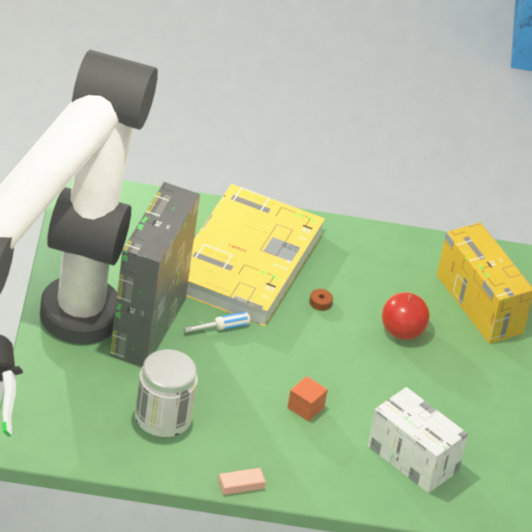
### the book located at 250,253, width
0.17 m

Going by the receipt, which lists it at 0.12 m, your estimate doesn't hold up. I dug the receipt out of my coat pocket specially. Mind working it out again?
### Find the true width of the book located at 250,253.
0.12 m

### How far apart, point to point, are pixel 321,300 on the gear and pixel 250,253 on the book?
0.1 m

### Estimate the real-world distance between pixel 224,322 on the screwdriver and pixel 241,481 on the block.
0.23 m

